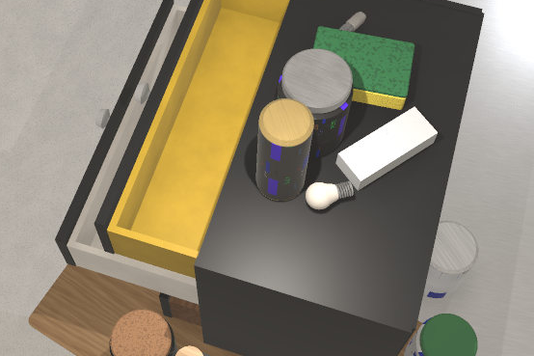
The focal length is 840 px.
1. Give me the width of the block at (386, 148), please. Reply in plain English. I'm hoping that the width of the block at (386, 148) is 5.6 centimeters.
The span of the block at (386, 148) from edge to edge is 4.4 centimeters.
